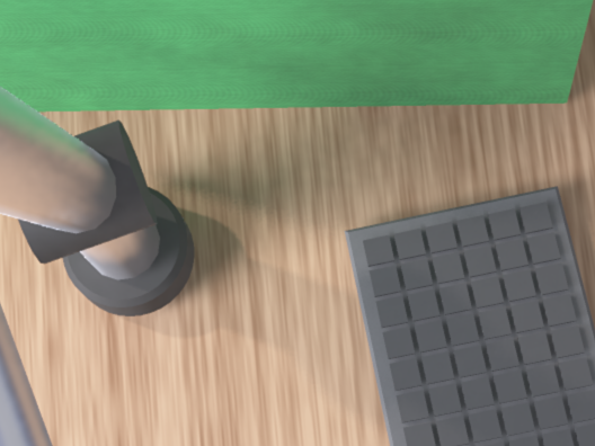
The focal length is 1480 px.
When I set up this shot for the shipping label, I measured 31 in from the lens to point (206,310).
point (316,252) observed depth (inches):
31.1
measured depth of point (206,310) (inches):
31
